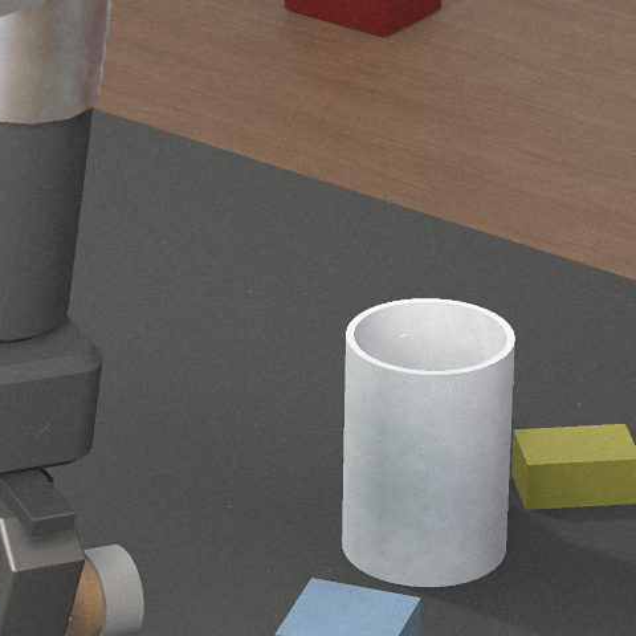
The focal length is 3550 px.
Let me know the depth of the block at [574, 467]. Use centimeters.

About 143 centimeters

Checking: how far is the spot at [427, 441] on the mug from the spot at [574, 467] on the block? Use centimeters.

About 10 centimeters

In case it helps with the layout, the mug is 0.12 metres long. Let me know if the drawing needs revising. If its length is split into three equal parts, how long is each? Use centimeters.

4 centimeters

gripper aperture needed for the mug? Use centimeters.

About 7 centimeters

